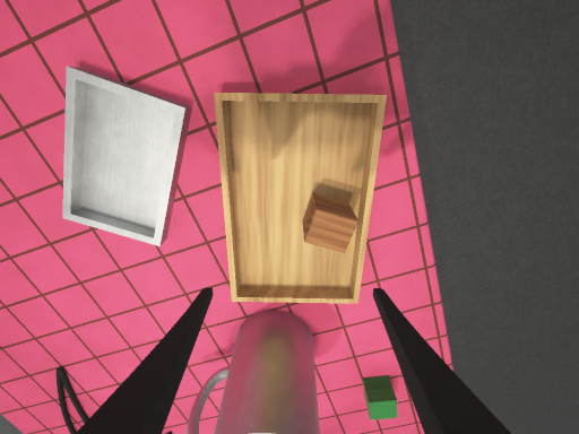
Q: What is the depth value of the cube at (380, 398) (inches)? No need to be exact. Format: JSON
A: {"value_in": 12}
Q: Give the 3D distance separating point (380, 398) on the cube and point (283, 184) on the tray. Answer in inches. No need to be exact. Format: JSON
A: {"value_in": 10}
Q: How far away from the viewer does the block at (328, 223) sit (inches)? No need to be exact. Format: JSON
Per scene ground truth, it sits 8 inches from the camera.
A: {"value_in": 8}
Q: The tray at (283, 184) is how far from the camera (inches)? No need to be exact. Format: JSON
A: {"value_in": 9}
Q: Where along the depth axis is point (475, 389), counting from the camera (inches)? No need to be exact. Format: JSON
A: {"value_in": 69}
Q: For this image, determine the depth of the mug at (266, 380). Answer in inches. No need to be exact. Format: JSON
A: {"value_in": 9}
